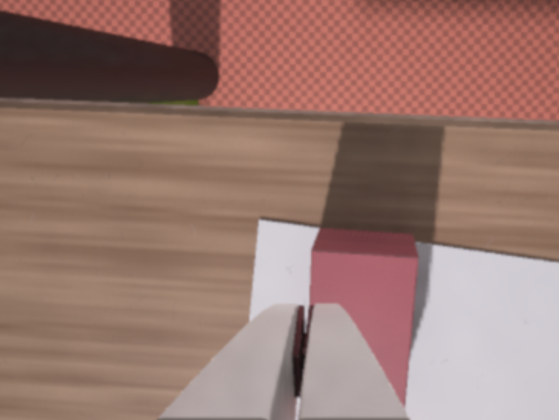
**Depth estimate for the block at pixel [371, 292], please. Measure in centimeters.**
14.9 cm

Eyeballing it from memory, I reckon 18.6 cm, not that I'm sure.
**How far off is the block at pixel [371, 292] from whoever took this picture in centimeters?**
14.9 cm

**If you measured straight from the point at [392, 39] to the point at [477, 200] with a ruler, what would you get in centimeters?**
83.1 cm

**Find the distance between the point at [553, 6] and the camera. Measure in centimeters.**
85.7 cm

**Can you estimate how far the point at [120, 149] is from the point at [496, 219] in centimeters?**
12.8 cm

